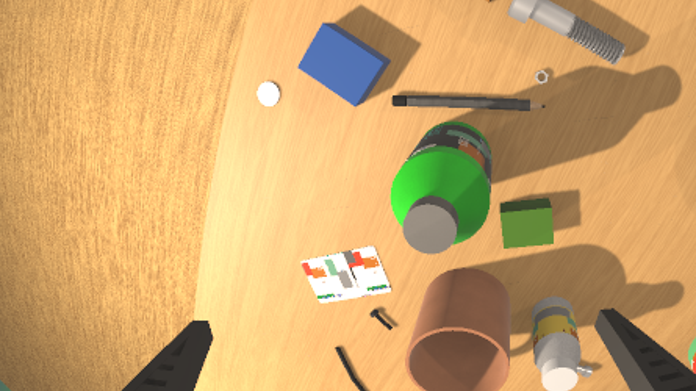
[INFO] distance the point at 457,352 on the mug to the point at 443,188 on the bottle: 0.226 m
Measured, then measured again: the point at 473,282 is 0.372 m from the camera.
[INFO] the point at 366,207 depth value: 0.408 m
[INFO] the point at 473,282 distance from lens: 0.372 m
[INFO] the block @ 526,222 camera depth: 0.338 m
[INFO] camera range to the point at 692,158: 0.287 m
